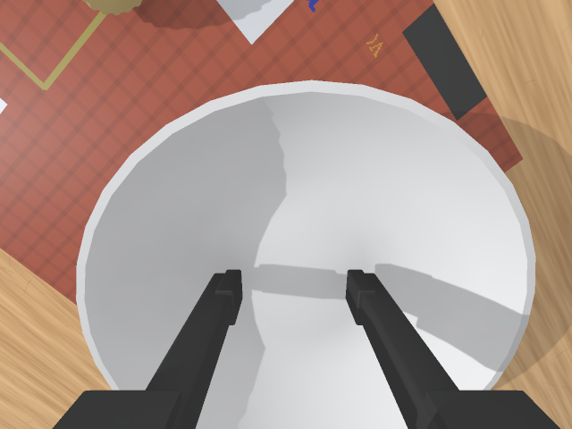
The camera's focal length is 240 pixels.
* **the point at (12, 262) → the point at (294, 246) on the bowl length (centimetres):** 14.9
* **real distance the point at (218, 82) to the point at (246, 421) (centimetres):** 16.7
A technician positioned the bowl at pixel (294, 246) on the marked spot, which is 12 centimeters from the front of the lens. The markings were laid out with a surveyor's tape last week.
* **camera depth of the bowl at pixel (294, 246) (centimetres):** 12
